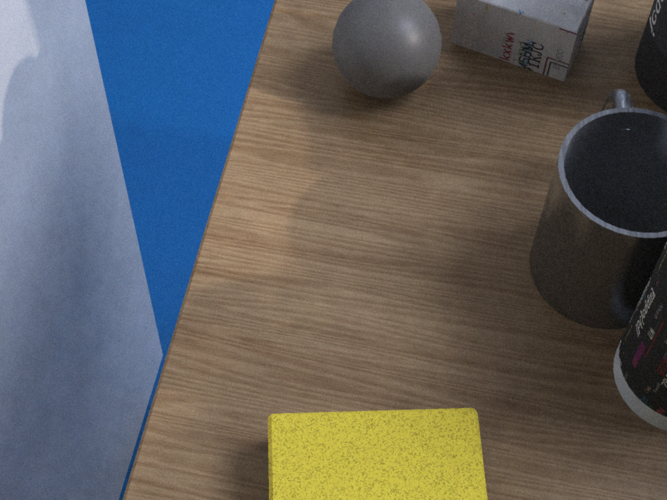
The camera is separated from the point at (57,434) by 1.191 m.
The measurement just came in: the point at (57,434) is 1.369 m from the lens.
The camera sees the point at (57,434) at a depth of 1.369 m.
